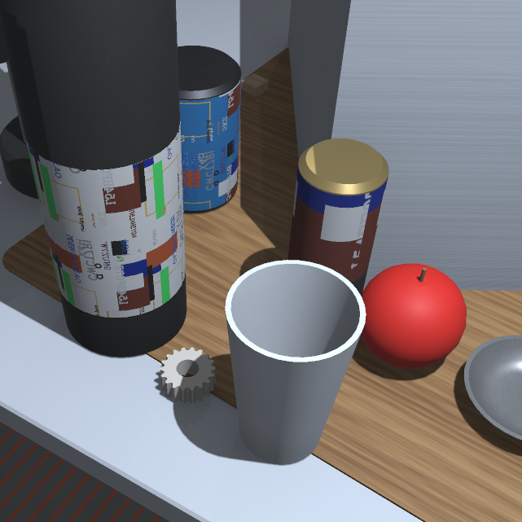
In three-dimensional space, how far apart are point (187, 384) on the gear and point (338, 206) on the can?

~5.7 inches.

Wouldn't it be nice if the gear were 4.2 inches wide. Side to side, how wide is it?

~1.4 inches.

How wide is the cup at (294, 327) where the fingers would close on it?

~2.6 inches.

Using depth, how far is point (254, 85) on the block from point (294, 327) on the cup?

~14.5 inches.

